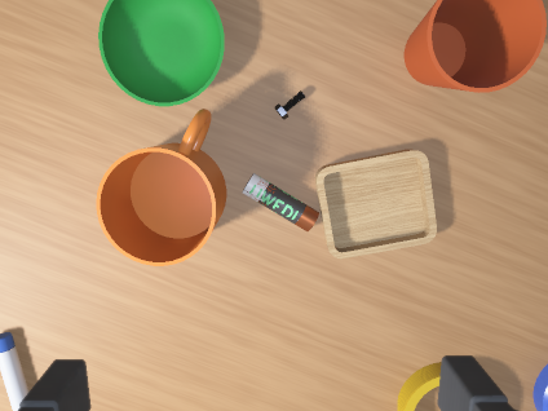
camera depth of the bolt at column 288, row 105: 412 millimetres.
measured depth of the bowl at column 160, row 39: 408 millimetres.
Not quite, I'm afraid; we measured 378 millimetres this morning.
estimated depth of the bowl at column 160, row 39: 378 millimetres.
